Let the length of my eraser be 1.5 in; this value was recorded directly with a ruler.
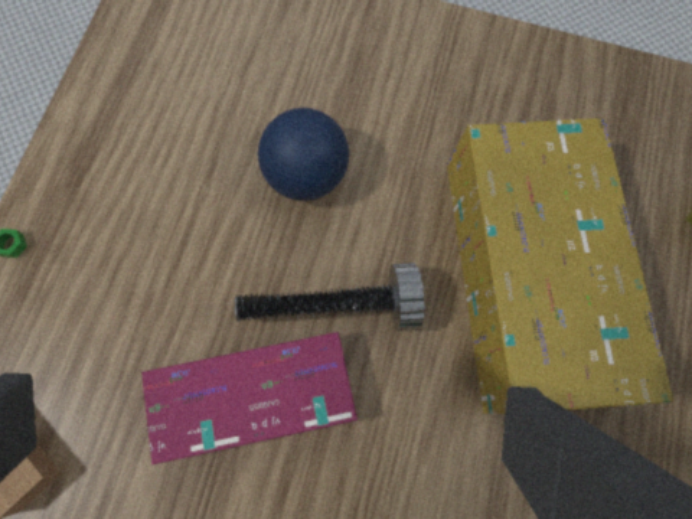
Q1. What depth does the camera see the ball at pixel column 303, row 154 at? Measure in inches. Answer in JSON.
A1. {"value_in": 11.5}

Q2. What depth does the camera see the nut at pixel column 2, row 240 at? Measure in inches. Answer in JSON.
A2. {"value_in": 12.5}

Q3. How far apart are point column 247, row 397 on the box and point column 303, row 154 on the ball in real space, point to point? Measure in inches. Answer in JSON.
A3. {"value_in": 5.3}

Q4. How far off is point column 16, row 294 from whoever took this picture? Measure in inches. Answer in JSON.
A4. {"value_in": 12.3}

